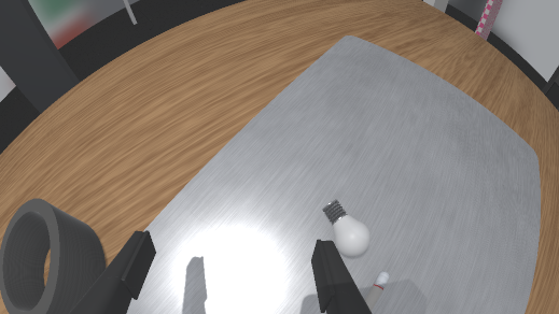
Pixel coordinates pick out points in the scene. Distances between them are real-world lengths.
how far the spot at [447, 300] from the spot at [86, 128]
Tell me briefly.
Roughly 0.38 metres in a straight line.

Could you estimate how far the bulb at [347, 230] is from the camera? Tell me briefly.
Looks like 0.12 metres.

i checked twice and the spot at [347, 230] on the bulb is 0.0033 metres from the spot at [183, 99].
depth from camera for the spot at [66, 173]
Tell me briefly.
It's 0.17 metres away.

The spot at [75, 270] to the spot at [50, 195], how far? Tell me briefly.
About 0.13 metres apart.

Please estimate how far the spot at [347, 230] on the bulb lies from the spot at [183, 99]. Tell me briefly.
0.0033 metres can't be right. It looks like about 0.19 metres.

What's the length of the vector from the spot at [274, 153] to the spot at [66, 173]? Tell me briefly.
roughly 0.22 metres

